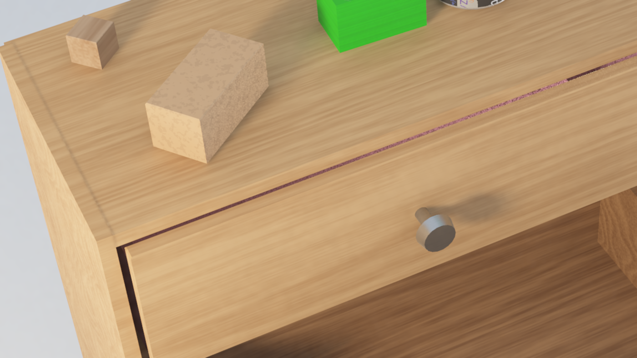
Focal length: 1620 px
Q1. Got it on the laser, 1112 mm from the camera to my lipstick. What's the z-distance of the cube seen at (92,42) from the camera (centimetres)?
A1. 111.9

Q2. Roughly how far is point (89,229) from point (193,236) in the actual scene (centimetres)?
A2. 6.6

